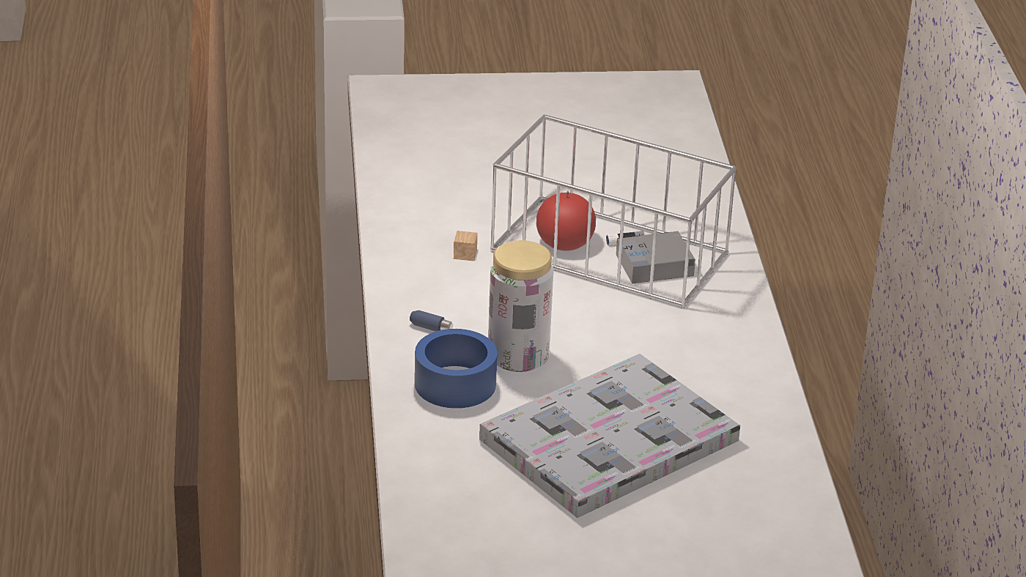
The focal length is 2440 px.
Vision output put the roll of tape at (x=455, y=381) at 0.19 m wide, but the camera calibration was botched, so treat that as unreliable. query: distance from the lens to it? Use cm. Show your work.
Actual span: about 9.7 cm
Edge pixels: (415, 368), (496, 368)
Apparent span = 496 - 415 = 81 px
Depth = focal length * actual span / apparent span = 2440 * 9.7 / 81 = 292.2 cm
